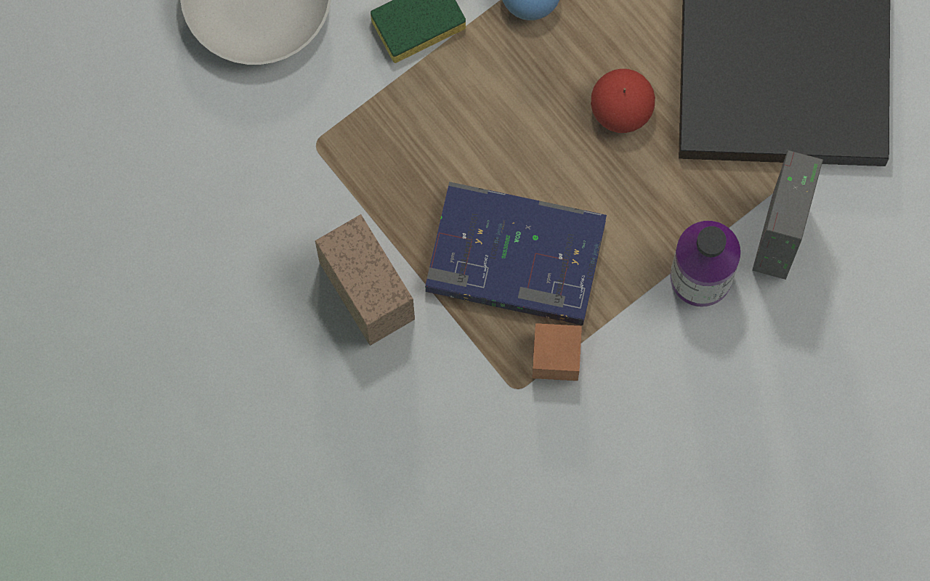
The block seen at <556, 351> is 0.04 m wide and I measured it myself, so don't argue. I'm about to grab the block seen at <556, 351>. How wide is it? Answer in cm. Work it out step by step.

True size ~ 4.0 cm, as given
There's nothing to calculate: the width is 4.0 cm.
